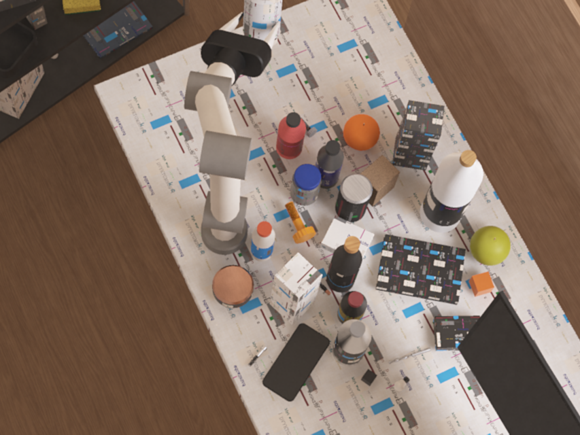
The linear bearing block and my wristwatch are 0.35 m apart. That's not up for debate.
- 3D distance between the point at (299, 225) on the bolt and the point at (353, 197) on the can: 0.14 m
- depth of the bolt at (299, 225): 2.62 m
